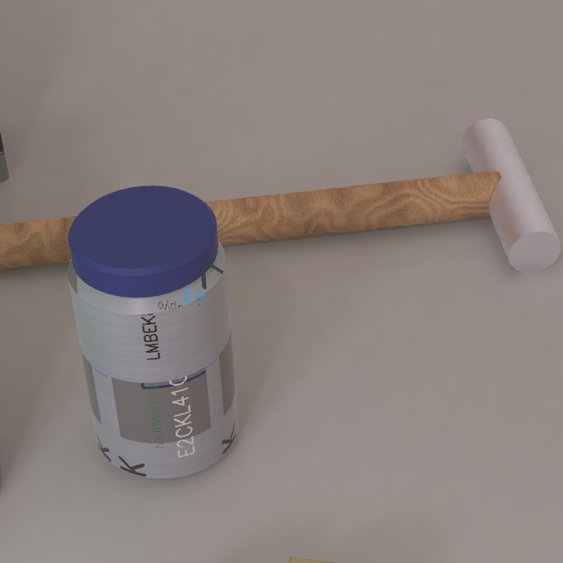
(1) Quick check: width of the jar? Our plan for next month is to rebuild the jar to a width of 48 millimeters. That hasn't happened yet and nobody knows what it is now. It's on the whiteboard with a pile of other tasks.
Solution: 65 millimeters or so.
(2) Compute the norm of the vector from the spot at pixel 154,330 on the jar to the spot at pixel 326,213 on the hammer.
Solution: It comes to 210 millimeters.
